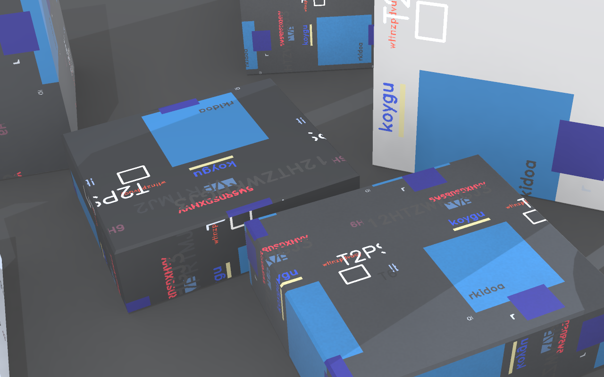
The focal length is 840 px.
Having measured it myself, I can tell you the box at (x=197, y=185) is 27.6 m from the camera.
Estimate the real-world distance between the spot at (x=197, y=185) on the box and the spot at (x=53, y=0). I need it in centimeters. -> Approx. 12.6 centimetres.
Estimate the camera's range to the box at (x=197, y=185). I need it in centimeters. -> It looks closer to 27.6 centimetres, so I'd double-check that 27.6 m.
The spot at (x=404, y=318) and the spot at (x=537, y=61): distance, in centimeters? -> Approx. 10.4 centimetres.
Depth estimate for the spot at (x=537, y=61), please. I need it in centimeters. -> Approx. 27.4 centimetres.
